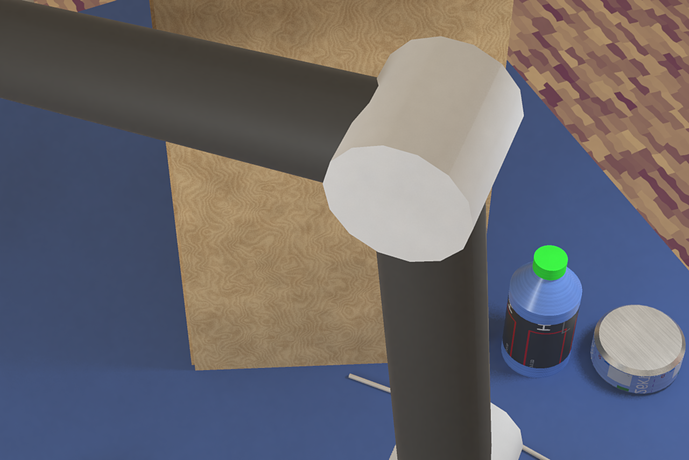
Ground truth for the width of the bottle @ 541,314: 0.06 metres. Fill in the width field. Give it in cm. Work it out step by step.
Physical span = 6.0 cm (as stated)
Answer: 6.0 cm
